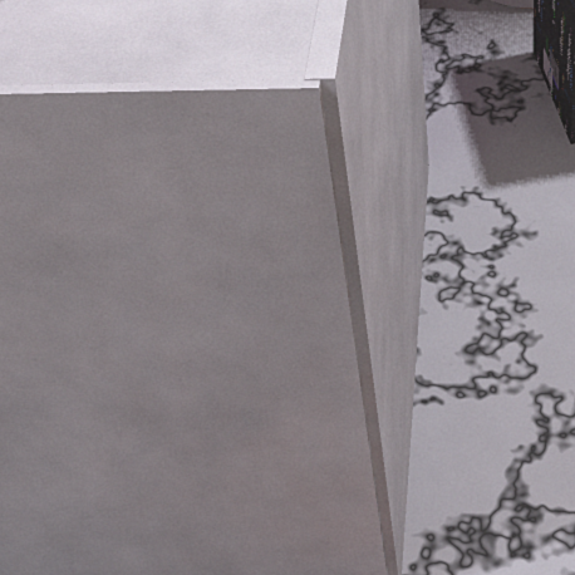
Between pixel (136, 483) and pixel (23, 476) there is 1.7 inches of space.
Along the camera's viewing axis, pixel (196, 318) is 15 inches out.
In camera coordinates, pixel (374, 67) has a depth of 15.7 inches.
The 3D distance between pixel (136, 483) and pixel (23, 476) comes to 1.7 inches.
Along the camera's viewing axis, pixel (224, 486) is 17.8 inches out.
